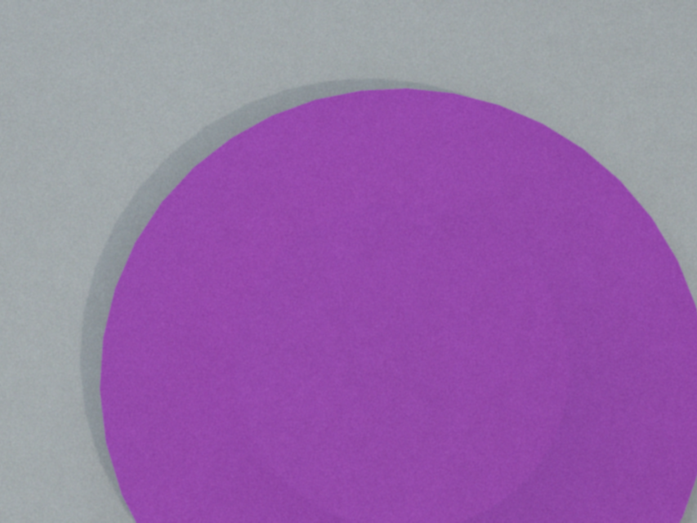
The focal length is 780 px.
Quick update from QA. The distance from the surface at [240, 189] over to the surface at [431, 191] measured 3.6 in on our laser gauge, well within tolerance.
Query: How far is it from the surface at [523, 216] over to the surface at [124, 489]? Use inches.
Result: 8.4 in
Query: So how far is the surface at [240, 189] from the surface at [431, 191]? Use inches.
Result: 3.6 in
